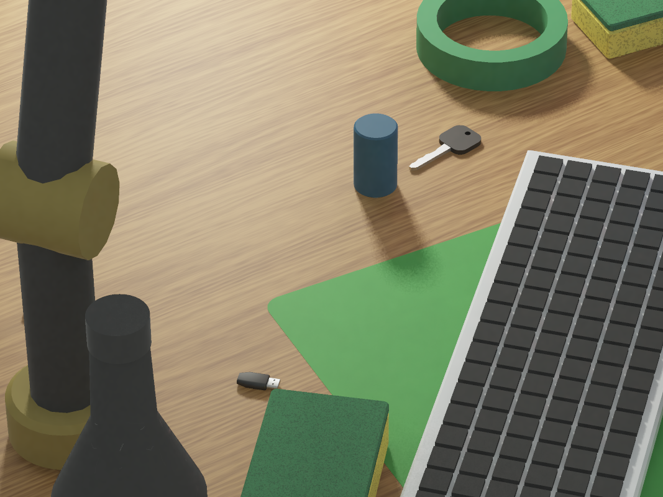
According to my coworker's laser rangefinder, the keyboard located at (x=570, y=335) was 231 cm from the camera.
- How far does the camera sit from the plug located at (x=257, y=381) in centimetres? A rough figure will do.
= 229
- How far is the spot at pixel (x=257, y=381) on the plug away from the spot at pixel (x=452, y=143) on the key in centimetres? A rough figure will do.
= 34
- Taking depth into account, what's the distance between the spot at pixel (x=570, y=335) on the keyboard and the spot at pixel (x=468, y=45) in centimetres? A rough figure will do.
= 42
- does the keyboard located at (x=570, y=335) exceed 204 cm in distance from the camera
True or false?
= true
